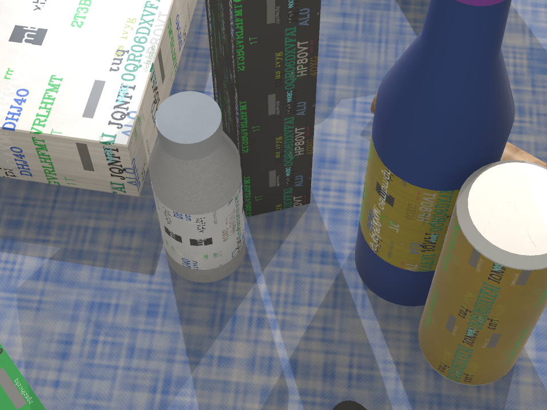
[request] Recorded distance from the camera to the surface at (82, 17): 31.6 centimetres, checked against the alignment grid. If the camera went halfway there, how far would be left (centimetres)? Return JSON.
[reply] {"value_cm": 15.8}
